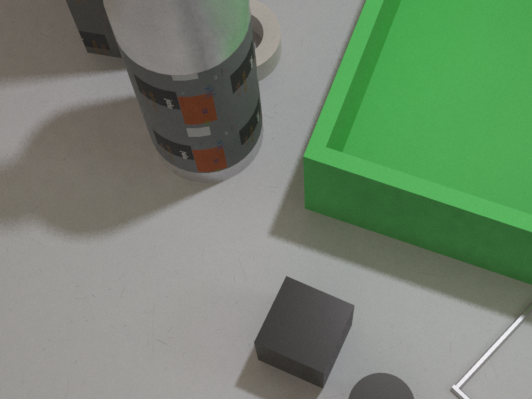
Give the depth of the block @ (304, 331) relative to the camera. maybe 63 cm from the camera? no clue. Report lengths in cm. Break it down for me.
Real size ≈ 4.4 cm
Opposite edges: (267, 315), (340, 347)
Size in pixels = √((340 − 267)² + (347 − 315)²) = 80 px
Focal length ≈ 980 px
Depth = focal length × real size / size in pixels = 980 × 4.4 / 80 = 53.9 cm
